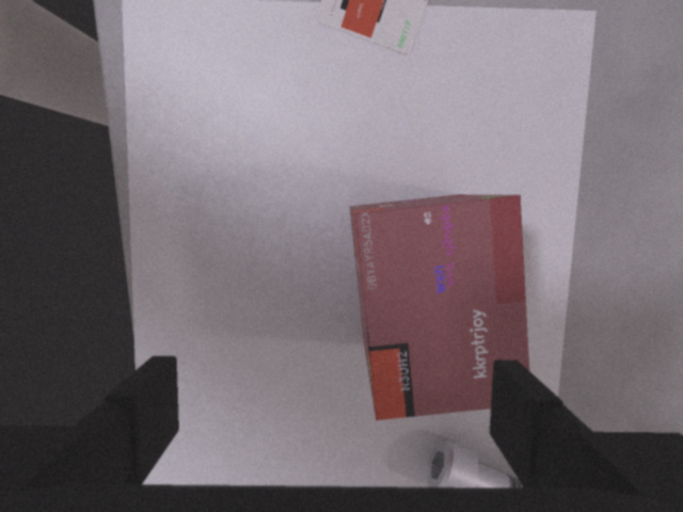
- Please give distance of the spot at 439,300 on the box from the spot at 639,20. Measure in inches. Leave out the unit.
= 8
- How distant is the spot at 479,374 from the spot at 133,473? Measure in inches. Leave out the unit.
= 5
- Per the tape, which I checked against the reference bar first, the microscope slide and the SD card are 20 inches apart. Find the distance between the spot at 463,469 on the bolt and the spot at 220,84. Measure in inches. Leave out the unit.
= 9.9
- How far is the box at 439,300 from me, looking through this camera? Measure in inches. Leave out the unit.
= 6.8
